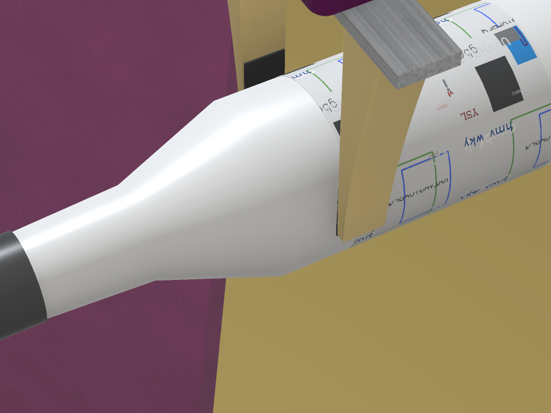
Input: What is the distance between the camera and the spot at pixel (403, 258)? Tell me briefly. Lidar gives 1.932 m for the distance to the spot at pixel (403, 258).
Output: 1.932 m, going by the figure you gave.
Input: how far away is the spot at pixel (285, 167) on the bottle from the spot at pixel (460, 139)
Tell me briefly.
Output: It comes to 0.064 m.
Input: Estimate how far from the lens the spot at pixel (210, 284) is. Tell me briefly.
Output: 1.124 m.
